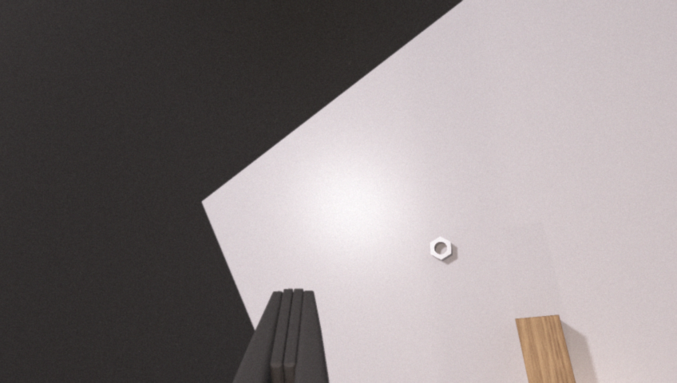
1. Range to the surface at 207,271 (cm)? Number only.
155.4
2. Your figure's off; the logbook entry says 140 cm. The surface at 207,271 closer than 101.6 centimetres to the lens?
nope
